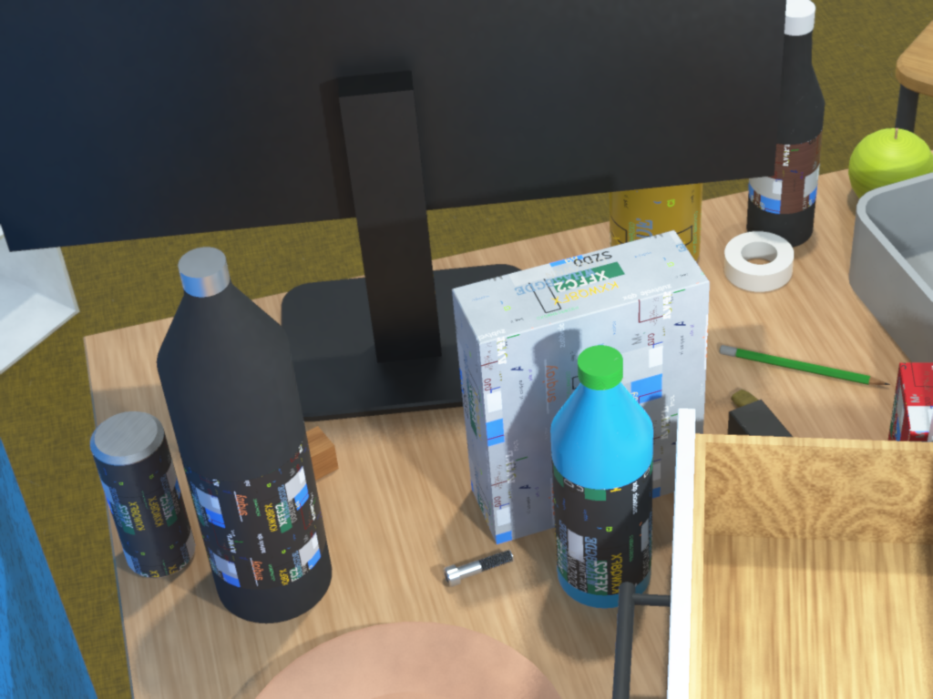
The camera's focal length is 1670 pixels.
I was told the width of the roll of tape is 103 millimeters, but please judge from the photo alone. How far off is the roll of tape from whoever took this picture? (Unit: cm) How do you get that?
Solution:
True size ≈ 5.9 cm
Edges: (724, 261), (793, 261)
Apparent size = 793 − 724 = 69 px
Depth = focal length × true size / apparent size = 1670 × 5.9 / 69 = 142.8 cm
